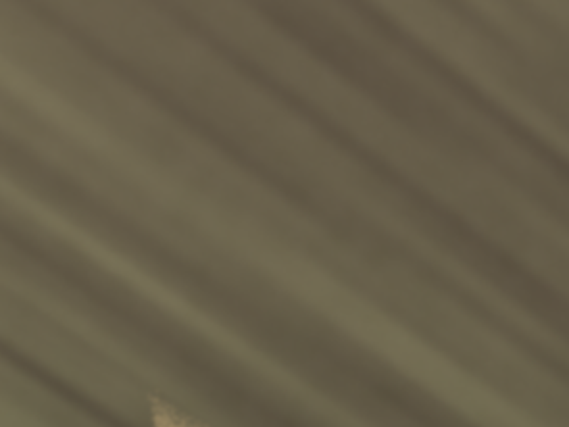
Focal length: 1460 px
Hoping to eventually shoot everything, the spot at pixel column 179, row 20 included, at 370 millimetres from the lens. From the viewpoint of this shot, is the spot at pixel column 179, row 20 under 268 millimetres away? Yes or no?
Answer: yes
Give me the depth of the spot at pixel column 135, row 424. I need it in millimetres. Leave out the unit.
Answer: 130
